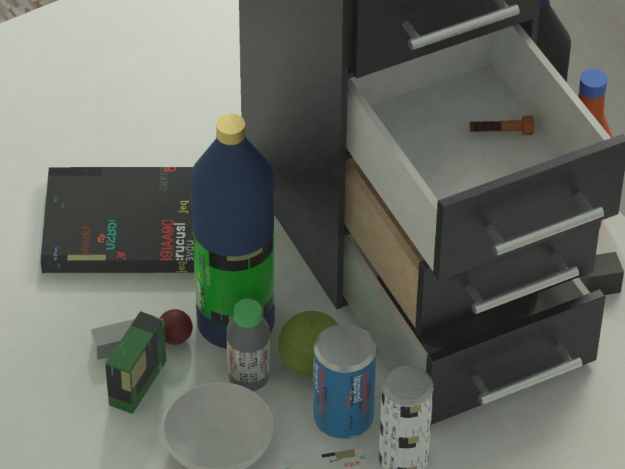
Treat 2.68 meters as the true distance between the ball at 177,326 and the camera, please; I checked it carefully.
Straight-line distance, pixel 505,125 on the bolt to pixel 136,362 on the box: 0.47 meters.
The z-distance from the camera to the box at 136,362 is 2.6 meters.
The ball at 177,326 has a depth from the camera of 2.68 meters.
